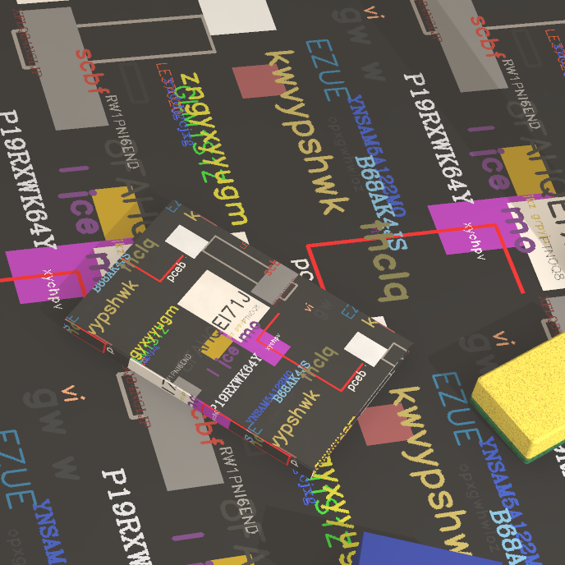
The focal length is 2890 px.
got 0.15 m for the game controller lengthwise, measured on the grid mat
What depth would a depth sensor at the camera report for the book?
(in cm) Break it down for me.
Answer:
True size: about 22.6 cm
Edge pixels: (116, 261), (362, 411)
Apparent size = sqrt((362 - 116)^2 + (411 - 261)^2) = 288 px
Distance from the camera = focal length * true size / apparent size = 2890 * 22.6 / 288 = 226.8 cm
